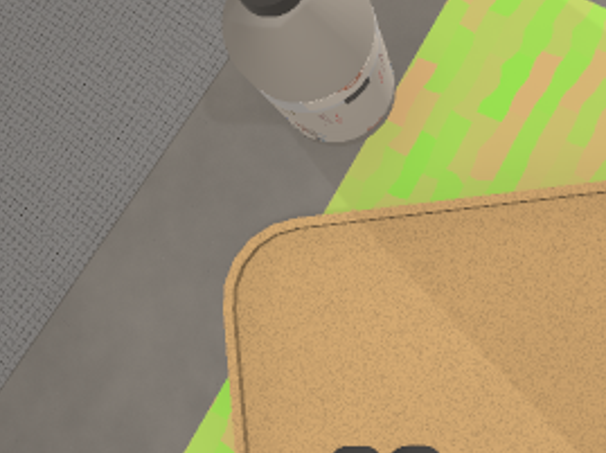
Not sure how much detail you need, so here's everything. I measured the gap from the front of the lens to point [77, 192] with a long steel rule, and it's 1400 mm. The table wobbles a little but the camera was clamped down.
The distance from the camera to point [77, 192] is 1400 mm.
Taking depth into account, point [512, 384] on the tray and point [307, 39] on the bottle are 226 mm apart.
